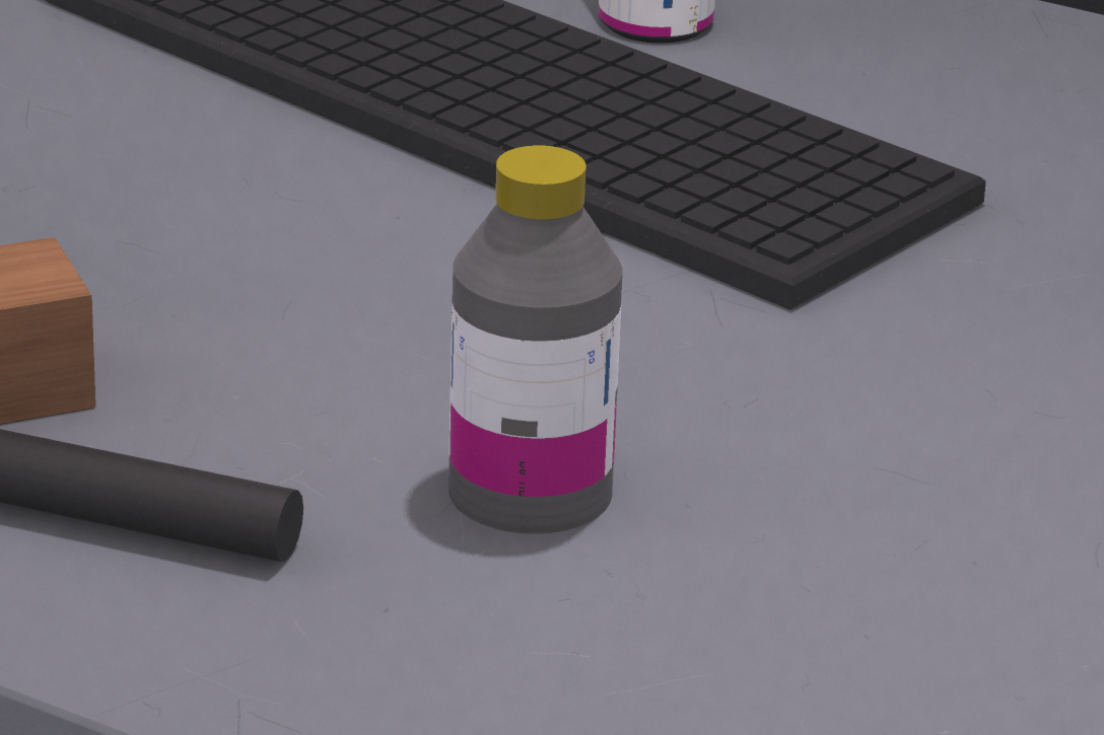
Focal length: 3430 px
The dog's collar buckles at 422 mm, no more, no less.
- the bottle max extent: 135 mm
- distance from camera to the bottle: 1147 mm
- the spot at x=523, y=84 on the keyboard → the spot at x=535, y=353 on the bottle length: 342 mm
